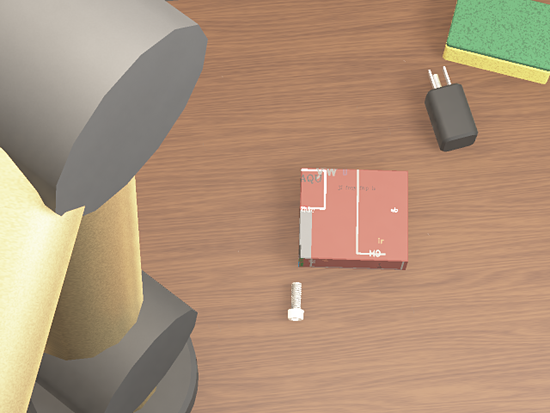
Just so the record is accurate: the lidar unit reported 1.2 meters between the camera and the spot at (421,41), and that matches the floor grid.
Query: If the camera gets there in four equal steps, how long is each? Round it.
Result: 0.3 meters
